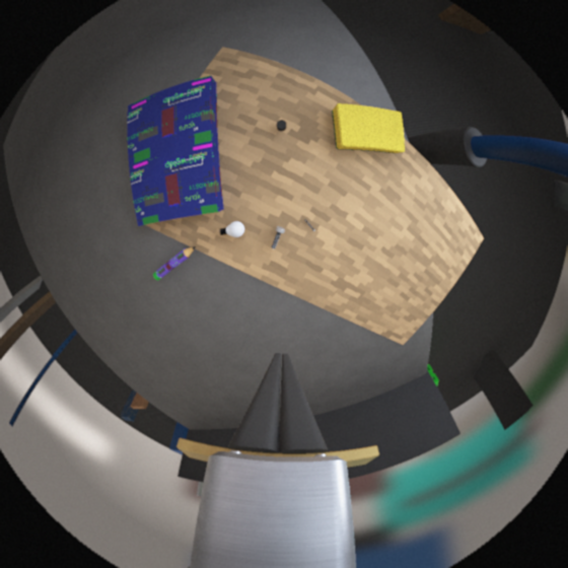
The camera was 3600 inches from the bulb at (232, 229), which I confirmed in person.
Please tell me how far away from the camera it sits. About 12 inches, going by the photo. Is 3600 inches a typo?
